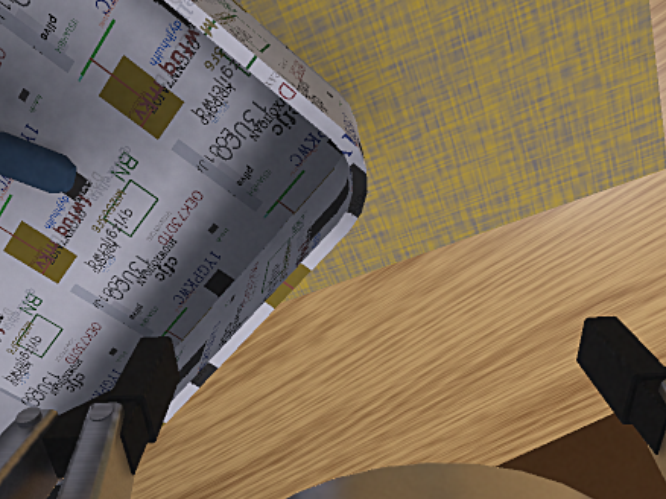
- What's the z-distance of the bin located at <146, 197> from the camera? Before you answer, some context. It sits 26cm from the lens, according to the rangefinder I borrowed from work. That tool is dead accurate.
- In camera coordinates, the bin located at <146, 197> has a depth of 26cm.
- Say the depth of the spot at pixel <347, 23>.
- Along the camera's viewing axis, the spot at pixel <347, 23> is 22.6cm out.
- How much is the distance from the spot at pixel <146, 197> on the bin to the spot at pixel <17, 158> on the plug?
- Measured point to point, the spot at pixel <146, 197> on the bin and the spot at pixel <17, 158> on the plug are 6.1cm apart.
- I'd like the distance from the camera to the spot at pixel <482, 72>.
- The distance between the lens and the spot at pixel <482, 72> is 23.6cm.
